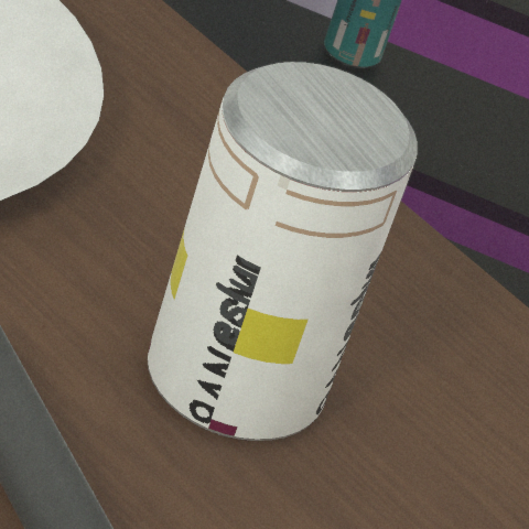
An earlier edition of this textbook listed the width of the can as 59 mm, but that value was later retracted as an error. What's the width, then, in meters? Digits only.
0.065

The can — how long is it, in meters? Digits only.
0.133

